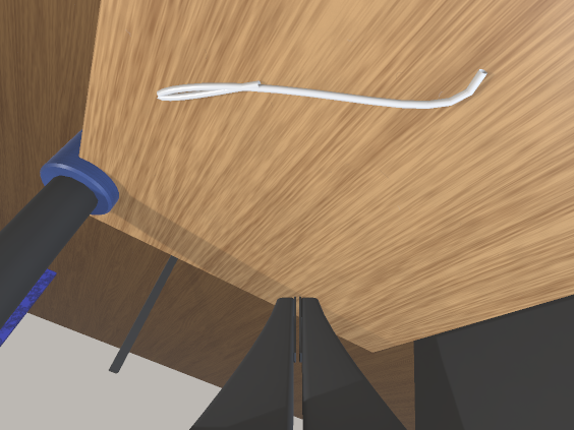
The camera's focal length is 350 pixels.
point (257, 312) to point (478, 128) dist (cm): 239.2
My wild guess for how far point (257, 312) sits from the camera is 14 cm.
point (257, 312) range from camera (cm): 251.3
